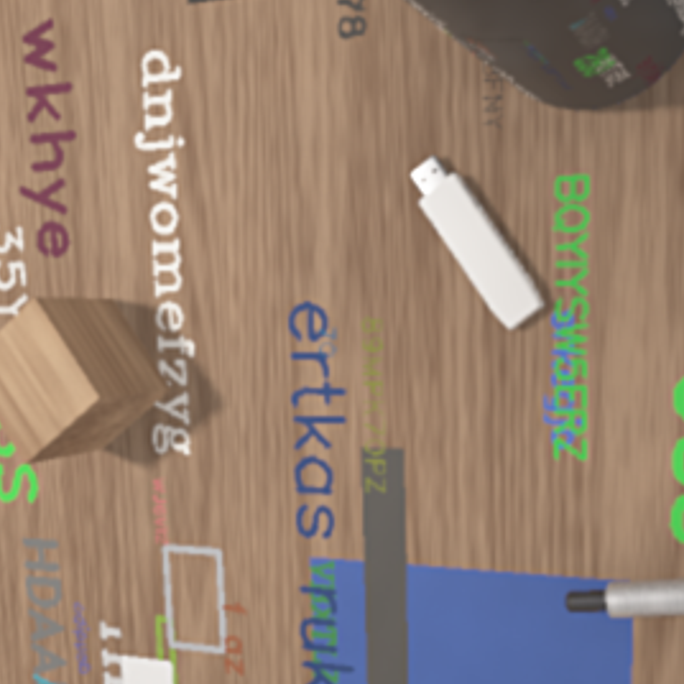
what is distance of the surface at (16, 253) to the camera In camera coordinates, the surface at (16, 253) has a depth of 12.5 inches.
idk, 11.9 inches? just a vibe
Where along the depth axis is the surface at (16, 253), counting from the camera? The distance between the lens and the surface at (16, 253) is 12.5 inches.
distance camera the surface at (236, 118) Relative to the camera, the surface at (236, 118) sits at a depth of 11.1 inches.
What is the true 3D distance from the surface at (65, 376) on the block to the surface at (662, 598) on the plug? As the crow flies, the surface at (65, 376) on the block to the surface at (662, 598) on the plug is 6.4 inches.
